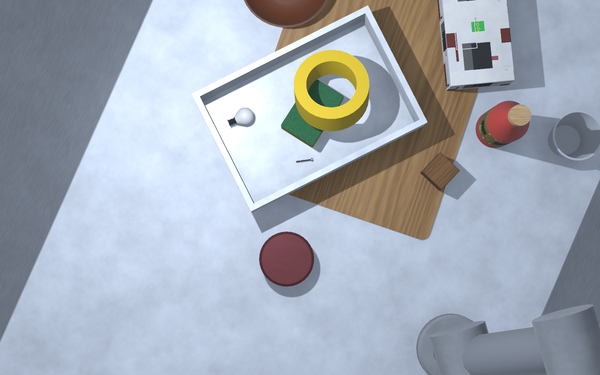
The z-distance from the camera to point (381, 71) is 199 centimeters.
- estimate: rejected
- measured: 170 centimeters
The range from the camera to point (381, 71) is 170 centimeters.
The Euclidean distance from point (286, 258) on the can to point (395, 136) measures 22 centimeters.
